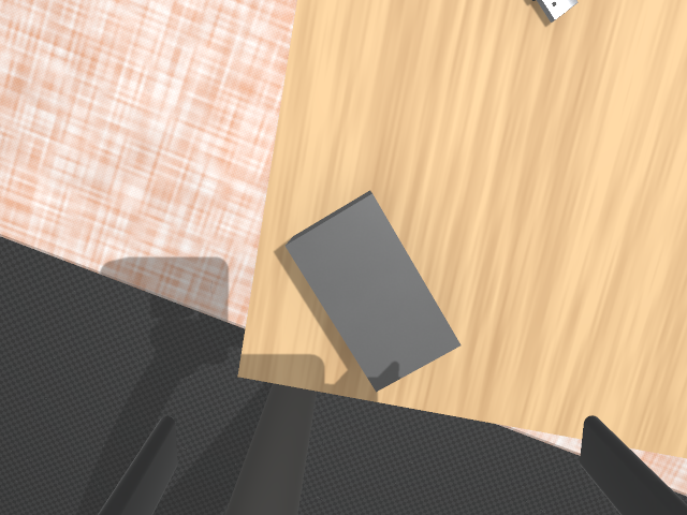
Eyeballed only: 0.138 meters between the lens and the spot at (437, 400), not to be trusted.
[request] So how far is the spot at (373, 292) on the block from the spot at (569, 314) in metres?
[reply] 0.103
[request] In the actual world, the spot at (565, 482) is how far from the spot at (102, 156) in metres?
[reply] 1.173
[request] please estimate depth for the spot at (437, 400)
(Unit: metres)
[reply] 0.259
